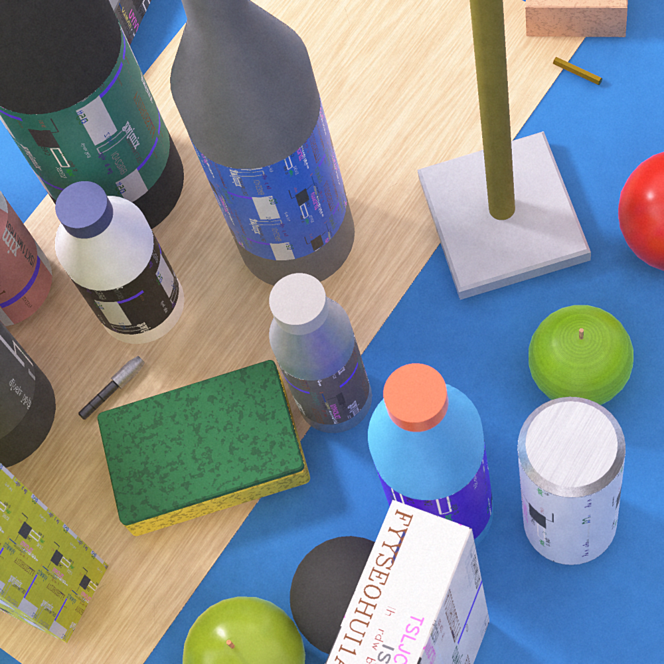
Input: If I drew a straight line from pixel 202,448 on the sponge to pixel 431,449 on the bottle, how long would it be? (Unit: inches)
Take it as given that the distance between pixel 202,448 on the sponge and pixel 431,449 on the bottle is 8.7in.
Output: 8.7in.
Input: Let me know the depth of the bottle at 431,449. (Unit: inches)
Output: Around 31.6in.
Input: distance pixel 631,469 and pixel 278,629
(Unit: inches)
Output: Around 10in.
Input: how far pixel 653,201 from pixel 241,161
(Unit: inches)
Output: Around 10.7in.
